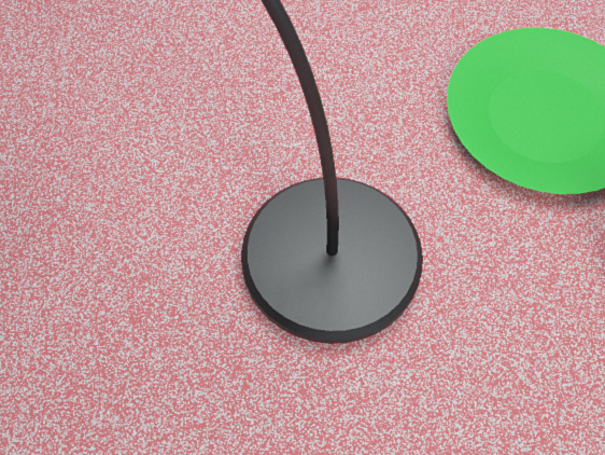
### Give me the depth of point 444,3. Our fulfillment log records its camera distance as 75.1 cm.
Relative to the camera, point 444,3 sits at a depth of 75.1 cm.

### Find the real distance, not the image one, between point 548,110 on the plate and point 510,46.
Point 548,110 on the plate and point 510,46 are 6.9 cm apart.

